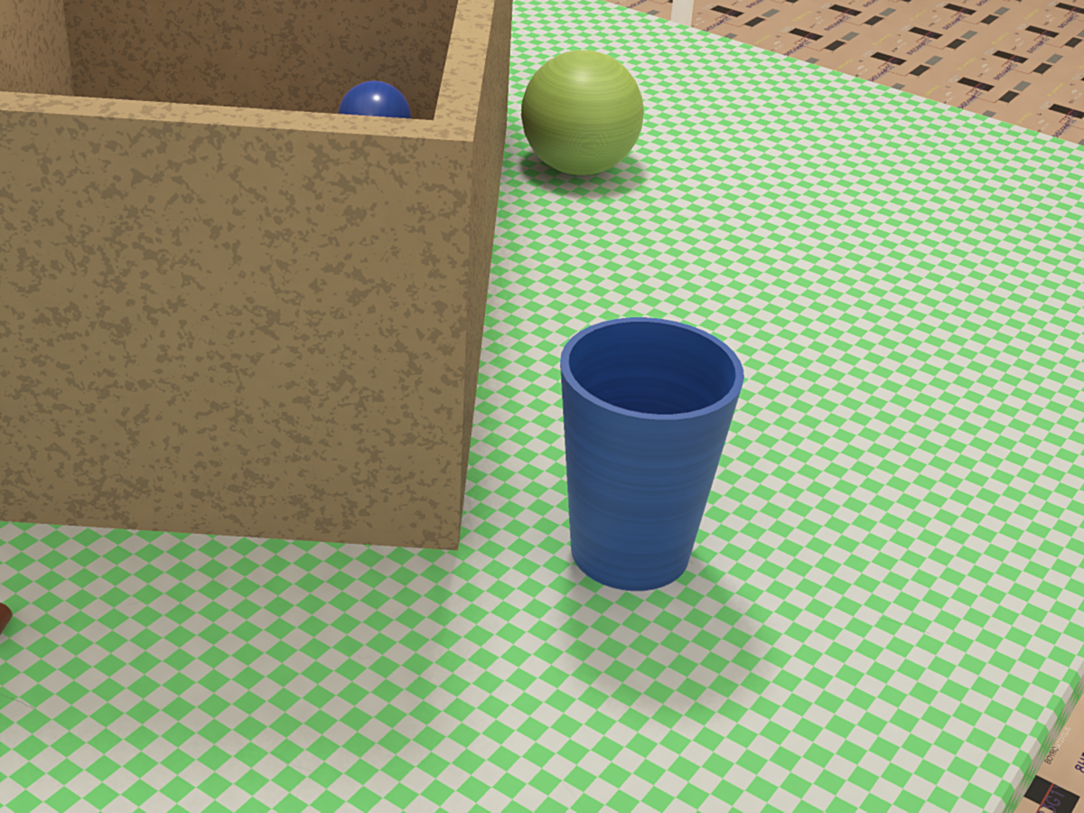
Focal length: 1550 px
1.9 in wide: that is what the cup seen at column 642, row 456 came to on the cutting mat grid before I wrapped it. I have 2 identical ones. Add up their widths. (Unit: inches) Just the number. 3.8
